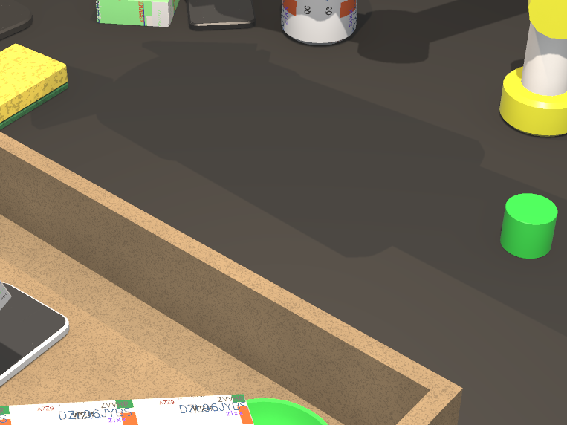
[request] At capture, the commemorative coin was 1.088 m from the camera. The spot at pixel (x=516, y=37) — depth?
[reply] approx. 1.179 m
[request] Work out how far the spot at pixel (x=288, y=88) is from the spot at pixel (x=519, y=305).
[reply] approx. 0.338 m
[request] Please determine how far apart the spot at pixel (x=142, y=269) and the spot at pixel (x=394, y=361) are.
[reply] approx. 0.214 m
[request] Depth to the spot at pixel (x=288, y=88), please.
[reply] approx. 1.098 m
